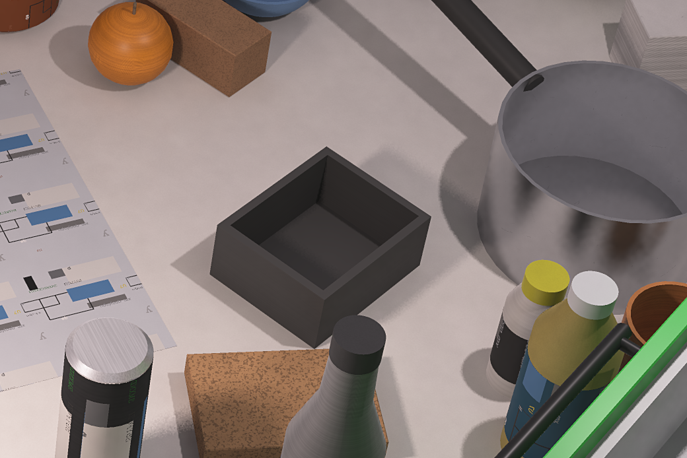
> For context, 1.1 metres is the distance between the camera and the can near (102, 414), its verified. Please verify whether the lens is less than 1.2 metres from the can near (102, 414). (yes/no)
Yes
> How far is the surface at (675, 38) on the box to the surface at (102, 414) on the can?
Around 0.5 metres
